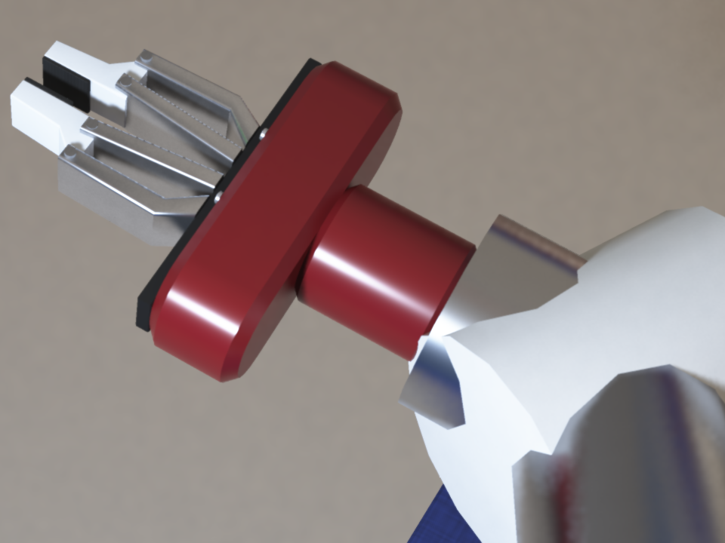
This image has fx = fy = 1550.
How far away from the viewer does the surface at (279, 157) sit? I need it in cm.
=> 57.7
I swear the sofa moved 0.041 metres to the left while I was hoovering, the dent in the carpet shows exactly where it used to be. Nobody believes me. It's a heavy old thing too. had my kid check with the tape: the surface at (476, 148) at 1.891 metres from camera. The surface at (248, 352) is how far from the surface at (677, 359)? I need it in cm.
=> 15.1
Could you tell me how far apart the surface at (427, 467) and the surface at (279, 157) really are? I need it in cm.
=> 107.7
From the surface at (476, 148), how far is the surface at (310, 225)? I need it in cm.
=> 134
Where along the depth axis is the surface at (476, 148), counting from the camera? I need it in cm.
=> 189.1
